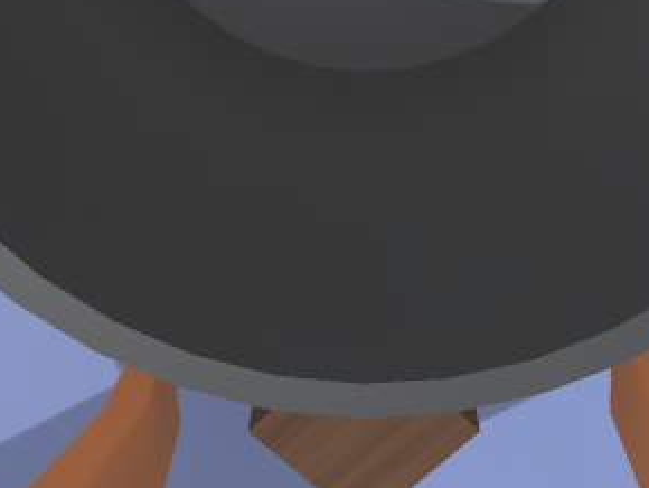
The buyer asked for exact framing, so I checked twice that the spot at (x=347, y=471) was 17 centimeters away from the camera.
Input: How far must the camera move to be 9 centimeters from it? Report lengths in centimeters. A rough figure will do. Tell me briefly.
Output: It works out to 8 centimeters.
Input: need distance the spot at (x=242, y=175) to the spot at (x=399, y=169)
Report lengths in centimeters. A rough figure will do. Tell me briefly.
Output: A string stretched from the spot at (x=242, y=175) to the spot at (x=399, y=169) would measure 2 centimeters.
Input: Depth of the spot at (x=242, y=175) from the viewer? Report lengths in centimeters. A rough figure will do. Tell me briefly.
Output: Along the camera's viewing axis, the spot at (x=242, y=175) is 12 centimeters out.
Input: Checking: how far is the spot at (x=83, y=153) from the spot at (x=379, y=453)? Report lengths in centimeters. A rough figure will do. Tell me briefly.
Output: Between the spot at (x=83, y=153) and the spot at (x=379, y=453), the distance is 8 centimeters.
